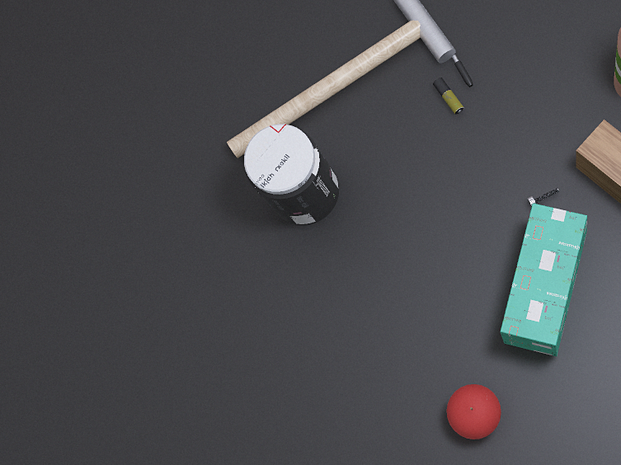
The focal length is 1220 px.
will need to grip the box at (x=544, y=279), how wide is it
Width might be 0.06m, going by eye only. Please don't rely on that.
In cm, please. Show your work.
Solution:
Depth ≈ 138.7 cm
Opposite edges: (515, 272), (573, 286)
Size in the image = √((573 - 515)² + (286 - 272)²) = 60 px
Actual size = depth · size in the image / focal length = 138.7 · 60 / 1220 = 6.8 cm
